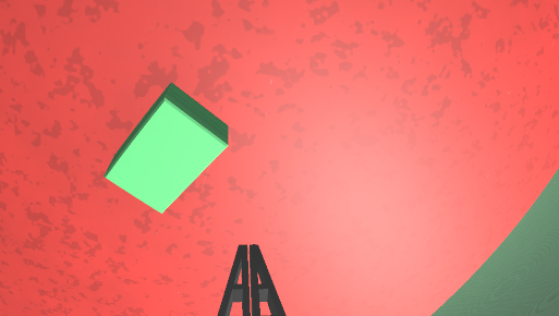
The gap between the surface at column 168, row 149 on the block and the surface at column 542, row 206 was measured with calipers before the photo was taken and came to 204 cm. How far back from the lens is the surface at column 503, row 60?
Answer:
19 cm
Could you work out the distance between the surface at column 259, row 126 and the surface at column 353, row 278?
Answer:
17 cm
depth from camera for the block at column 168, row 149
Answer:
17 cm
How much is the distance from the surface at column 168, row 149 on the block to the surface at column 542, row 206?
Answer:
204 cm
